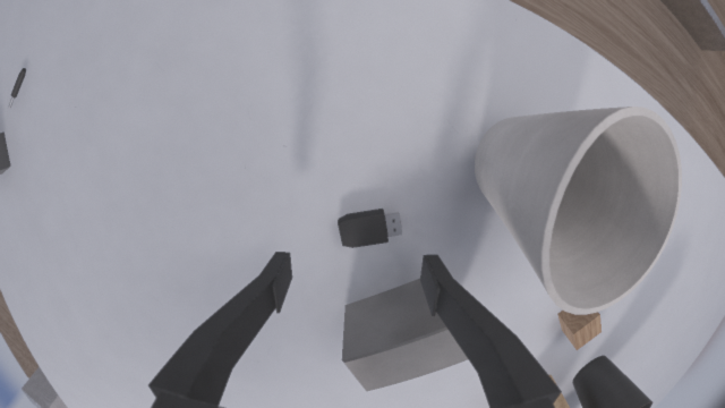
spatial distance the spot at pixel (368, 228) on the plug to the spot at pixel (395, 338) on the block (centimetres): 6.6
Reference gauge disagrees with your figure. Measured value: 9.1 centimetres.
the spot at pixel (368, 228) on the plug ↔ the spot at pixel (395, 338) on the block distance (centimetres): 9.1
